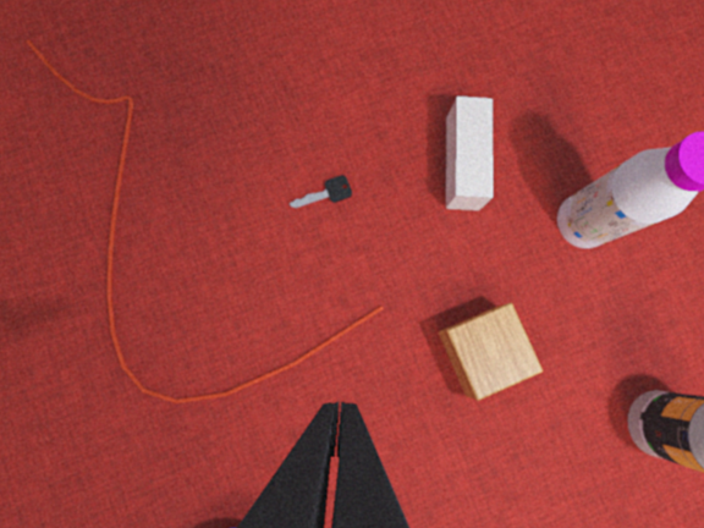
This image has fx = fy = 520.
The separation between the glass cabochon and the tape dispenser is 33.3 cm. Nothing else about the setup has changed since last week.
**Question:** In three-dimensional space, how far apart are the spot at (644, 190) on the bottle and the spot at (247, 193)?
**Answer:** Roughly 27.5 cm in a straight line.

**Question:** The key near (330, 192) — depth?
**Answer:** It's about 40.4 cm away.

